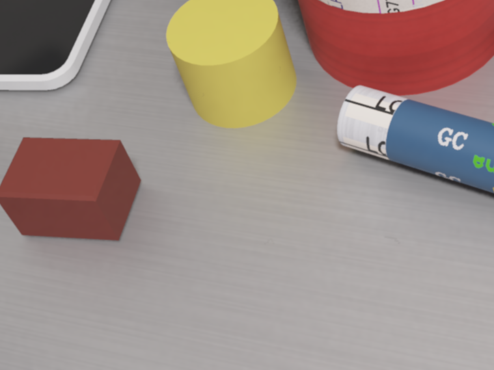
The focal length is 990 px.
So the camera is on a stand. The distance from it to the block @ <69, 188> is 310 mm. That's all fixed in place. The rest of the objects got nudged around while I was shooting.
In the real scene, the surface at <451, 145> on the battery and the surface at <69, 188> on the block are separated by 120 mm, point to point.
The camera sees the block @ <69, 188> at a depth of 310 mm.
